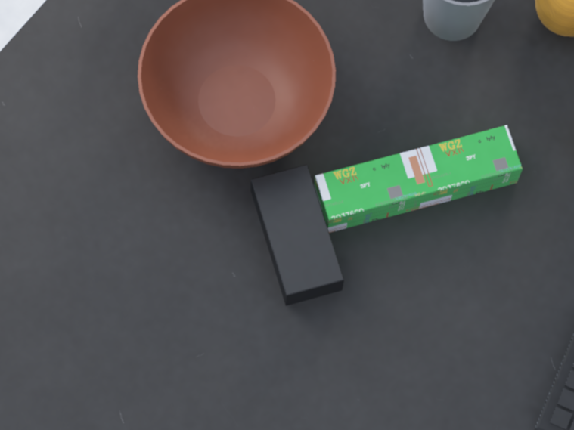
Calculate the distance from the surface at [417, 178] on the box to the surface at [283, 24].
About 0.2 m.
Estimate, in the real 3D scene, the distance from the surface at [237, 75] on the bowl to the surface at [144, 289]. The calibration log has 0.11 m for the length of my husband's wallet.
~0.23 m
